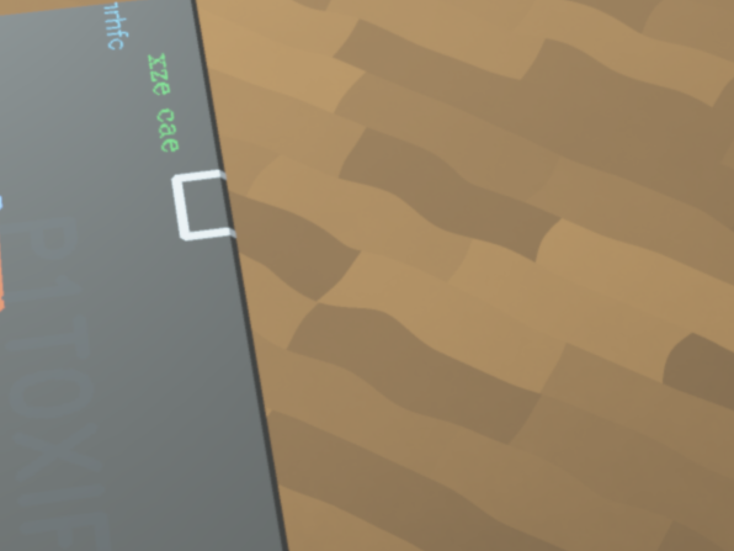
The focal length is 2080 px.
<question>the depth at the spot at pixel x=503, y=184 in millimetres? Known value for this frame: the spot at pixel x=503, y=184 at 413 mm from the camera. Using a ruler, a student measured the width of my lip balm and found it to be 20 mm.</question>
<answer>413 mm</answer>
